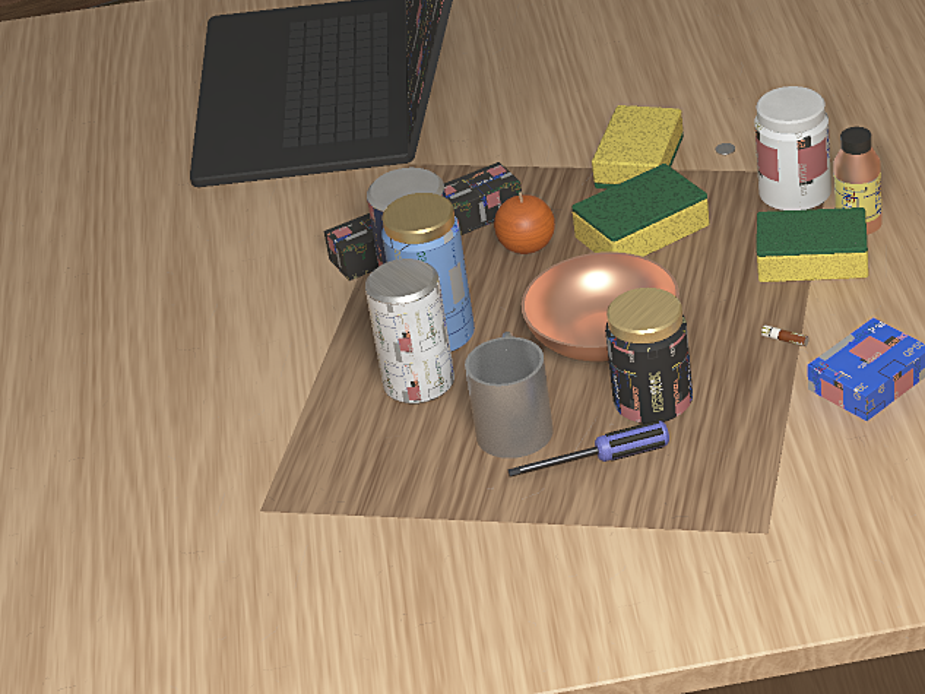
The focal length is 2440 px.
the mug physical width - 0.07 metres.
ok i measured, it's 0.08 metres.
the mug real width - 0.08 metres.
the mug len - 0.13 metres.
